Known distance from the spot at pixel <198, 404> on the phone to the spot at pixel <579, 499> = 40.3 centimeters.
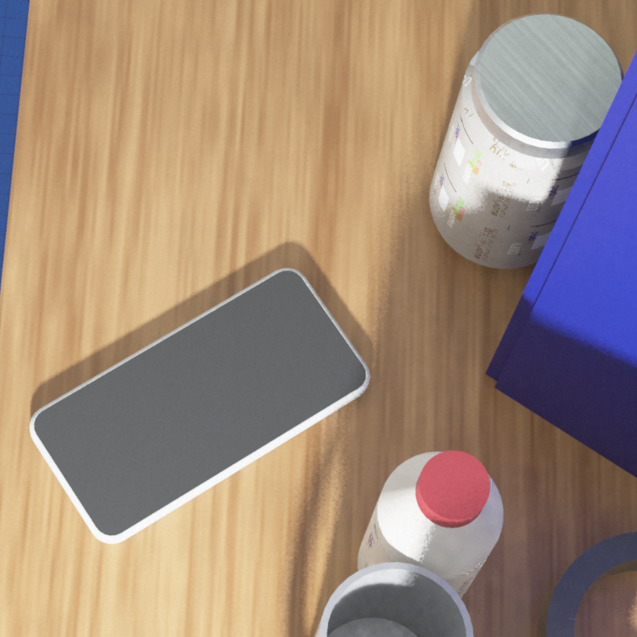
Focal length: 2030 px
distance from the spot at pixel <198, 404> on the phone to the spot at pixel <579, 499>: 40.3 centimeters
